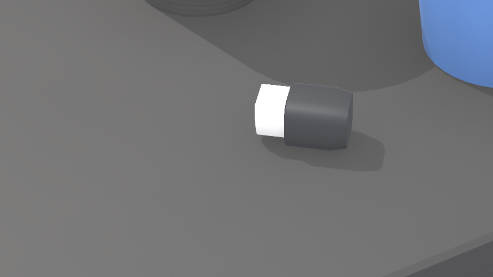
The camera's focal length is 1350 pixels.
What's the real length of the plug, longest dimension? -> 0.035 meters
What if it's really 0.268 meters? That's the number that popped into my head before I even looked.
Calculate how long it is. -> 0.035 meters
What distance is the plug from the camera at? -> 0.478 meters
